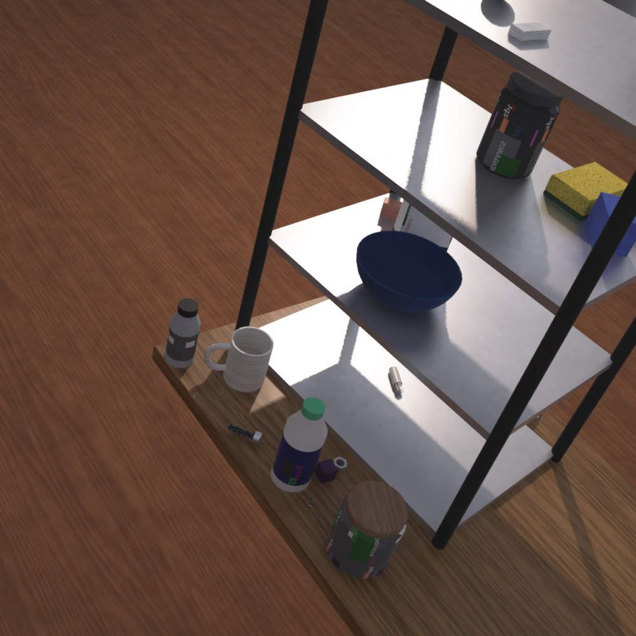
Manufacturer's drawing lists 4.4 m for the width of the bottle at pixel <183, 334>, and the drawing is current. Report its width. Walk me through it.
4.4 m can't be right, so I'll go by the picture.
Depth ≈ 127.5 cm
Edge pixels: (169, 330), (198, 335)
Size in pixels = √((198 − 169)² + (335 − 330)²) = 29 px
Focal length ≈ 840 px
Real size = depth × size in pixels / focal length = 127.5 × 29 / 840 = 4.4 cm
